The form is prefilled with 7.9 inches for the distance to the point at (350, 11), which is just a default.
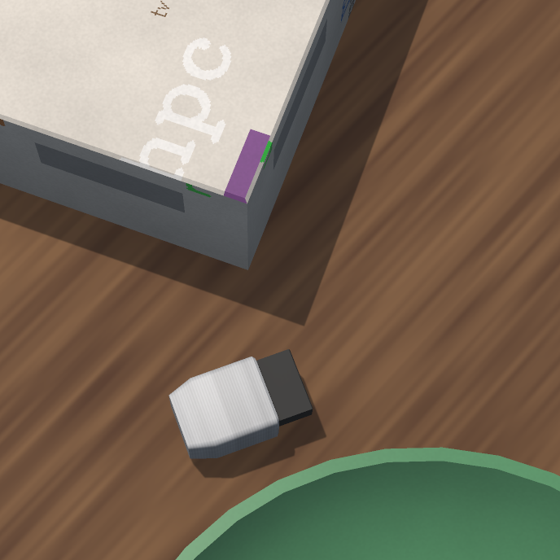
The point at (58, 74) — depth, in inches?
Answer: 13.7
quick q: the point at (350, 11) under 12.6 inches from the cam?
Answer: no
